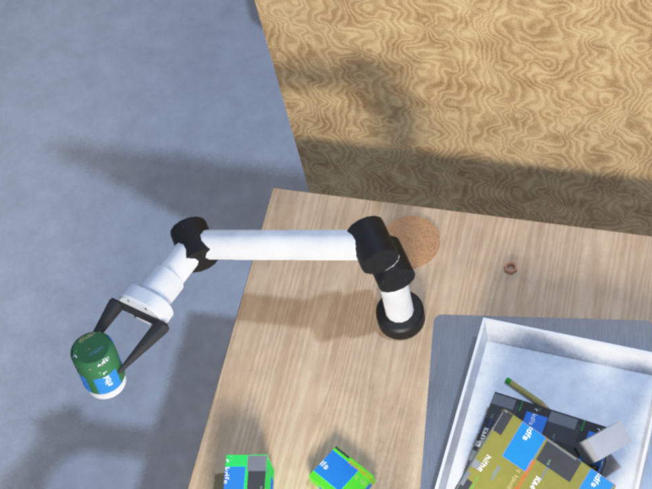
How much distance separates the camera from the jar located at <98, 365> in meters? 2.41
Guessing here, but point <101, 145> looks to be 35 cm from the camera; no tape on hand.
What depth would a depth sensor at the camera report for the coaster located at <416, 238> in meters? 2.78
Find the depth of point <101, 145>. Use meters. 3.87
